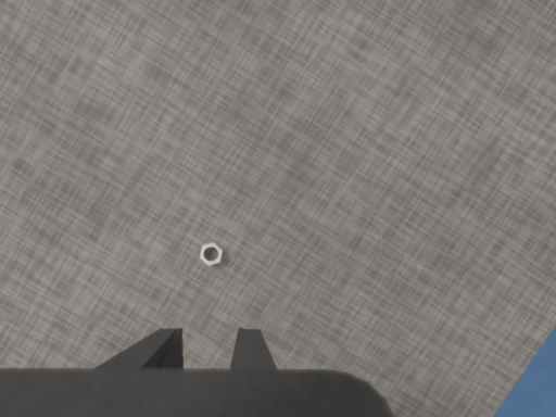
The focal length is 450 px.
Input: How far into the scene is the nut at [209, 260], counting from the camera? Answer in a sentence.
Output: The nut at [209, 260] sits 20.9 cm from the camera.
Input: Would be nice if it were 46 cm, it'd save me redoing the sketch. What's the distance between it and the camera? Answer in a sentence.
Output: Measured from the camera, the nut at [209, 260] is 20.9 cm away.
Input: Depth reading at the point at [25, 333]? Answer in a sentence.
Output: The depth of the point at [25, 333] is 21.4 cm.
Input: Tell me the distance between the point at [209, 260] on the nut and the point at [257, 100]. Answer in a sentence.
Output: A string stretched from the point at [209, 260] on the nut to the point at [257, 100] would measure 7.7 cm.
